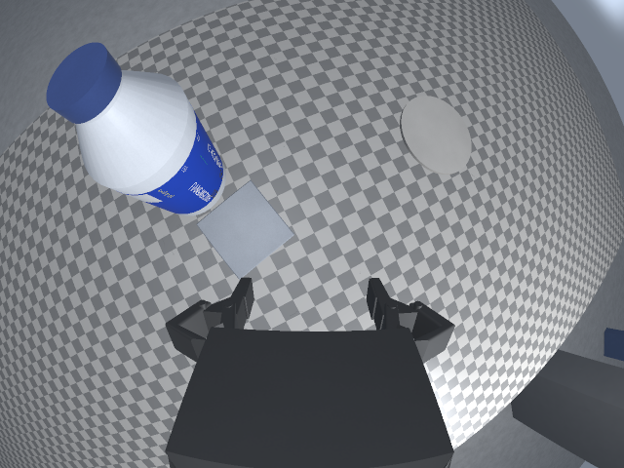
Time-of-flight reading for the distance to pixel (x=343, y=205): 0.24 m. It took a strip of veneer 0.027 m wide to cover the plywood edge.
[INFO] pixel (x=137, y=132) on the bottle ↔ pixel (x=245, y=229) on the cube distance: 0.1 m
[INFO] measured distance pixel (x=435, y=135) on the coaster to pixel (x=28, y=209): 0.466 m
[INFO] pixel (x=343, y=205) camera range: 0.24 m
